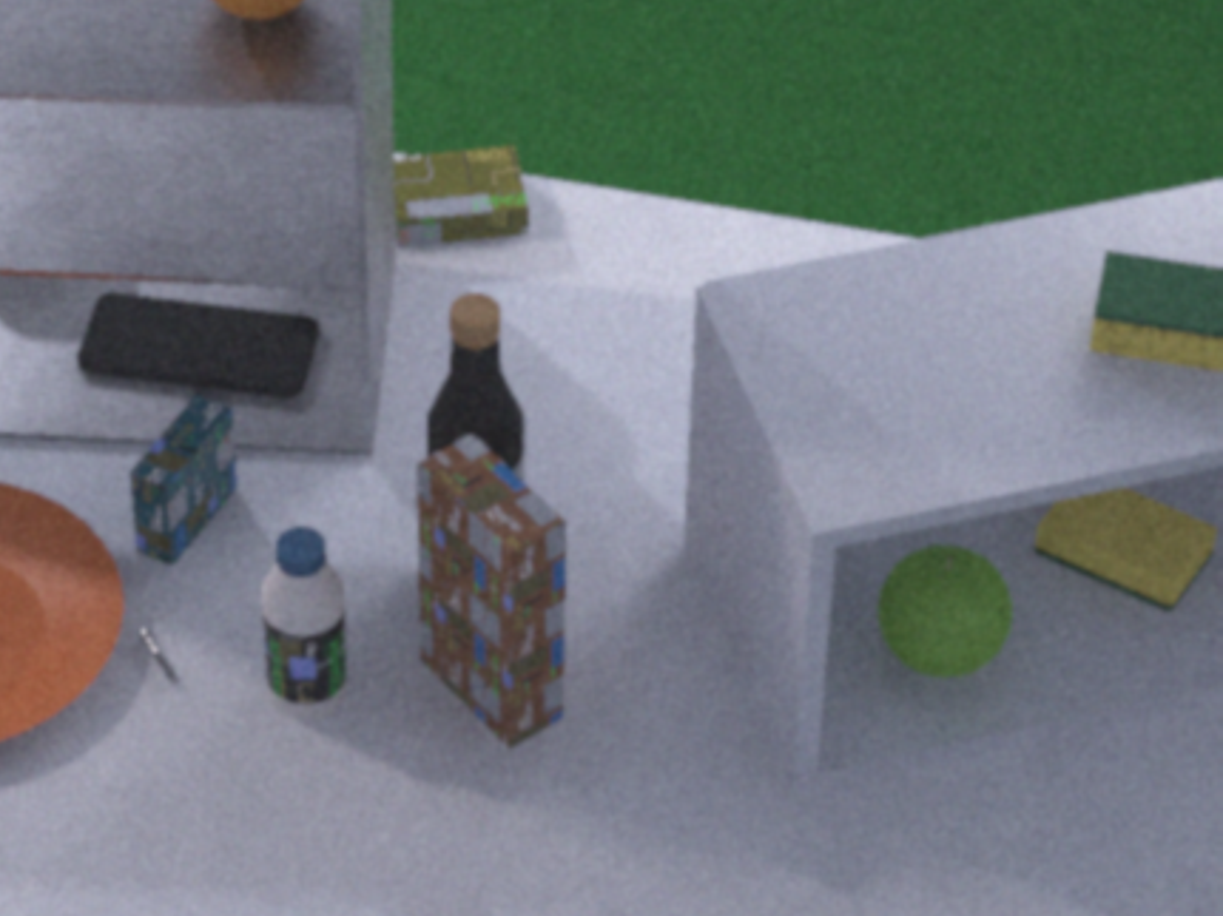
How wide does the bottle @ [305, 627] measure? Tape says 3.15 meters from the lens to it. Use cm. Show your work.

Distance from the camera = 315.0 cm, as given
Opposite edges: (266, 625), (342, 621)
Apparent size = sqrt((342 - 266)**2 + (625 - 621)**2) = 76 px
Focal length ~ 4130 px
Physical size = distance from the camera * apparent size / focal length = 315.0 * 76 / 4130 = 5.8 cm
